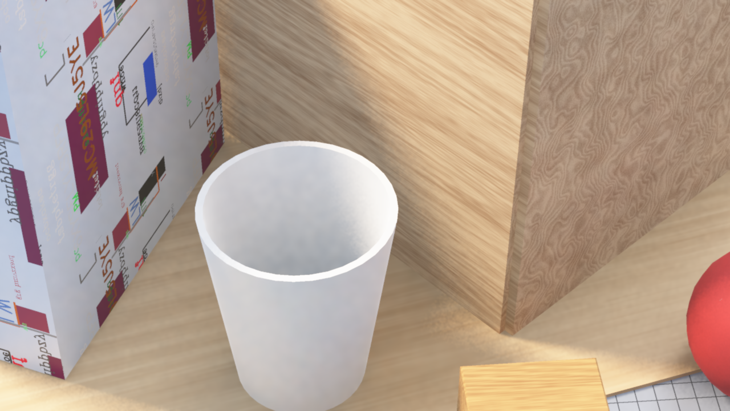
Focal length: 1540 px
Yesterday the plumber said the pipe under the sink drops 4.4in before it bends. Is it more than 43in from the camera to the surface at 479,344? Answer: No.
